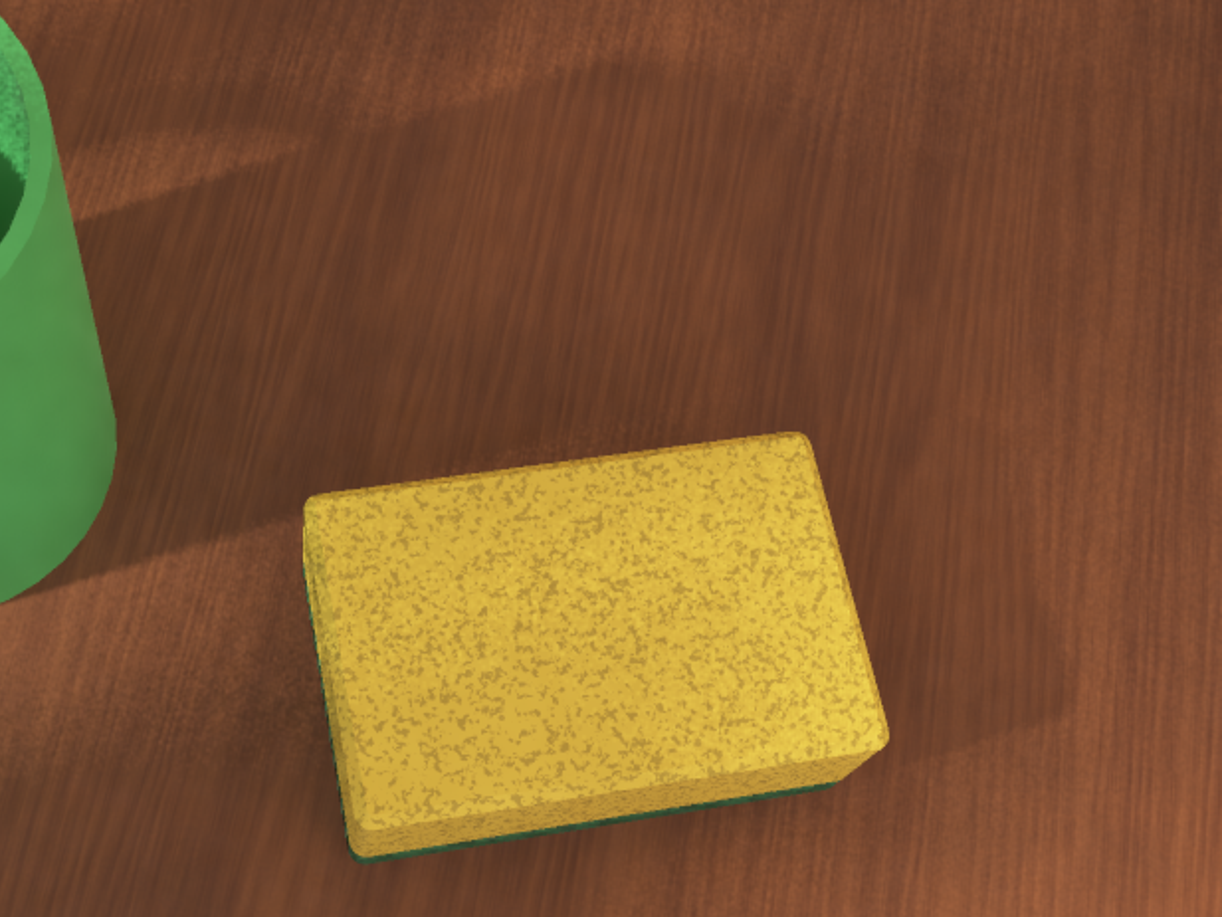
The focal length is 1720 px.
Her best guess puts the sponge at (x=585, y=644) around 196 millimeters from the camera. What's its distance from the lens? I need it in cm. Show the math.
True span ≈ 9.2 cm
Edge pixels: (322, 682), (850, 596)
Span in pixels = sqrt((850 - 322)^2 + (682 - 596)^2) = 535 px
Distance from the camera = focal length * true span / span in pixels = 1720 * 9.2 / 535 = 29.6 cm
